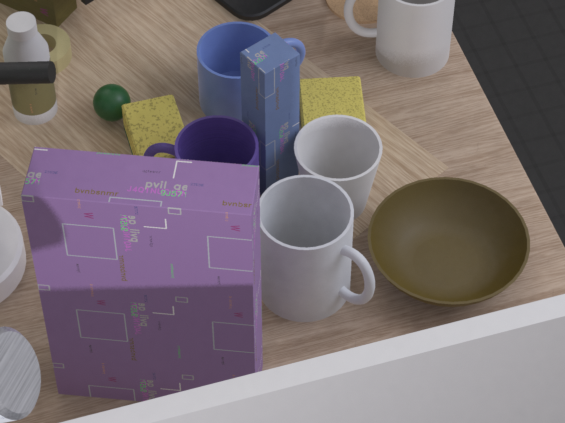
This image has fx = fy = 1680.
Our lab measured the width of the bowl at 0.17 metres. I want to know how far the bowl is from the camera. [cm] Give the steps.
Physical size ≈ 17.0 cm (your figure)
Edge pixels: (368, 241), (529, 241)
Apparent size = 529 - 368 = 161 px
Depth = focal length · physical size / apparent size = 1680 · 17.0 / 161 = 177.4 cm
